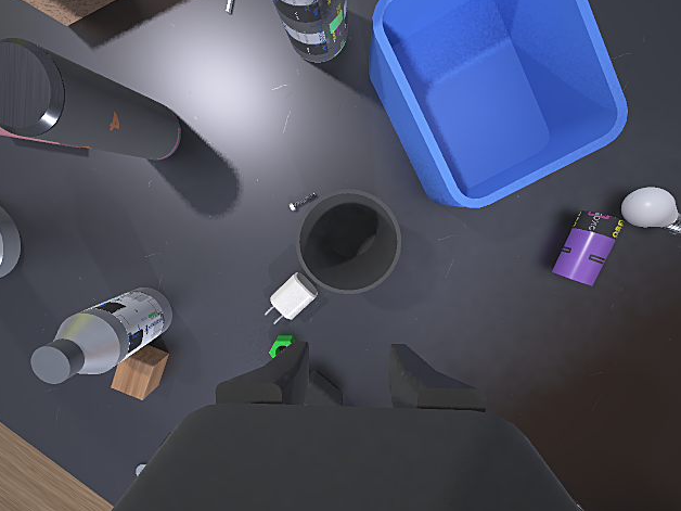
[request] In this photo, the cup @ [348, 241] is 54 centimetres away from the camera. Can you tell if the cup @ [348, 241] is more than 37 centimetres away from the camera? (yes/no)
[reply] yes
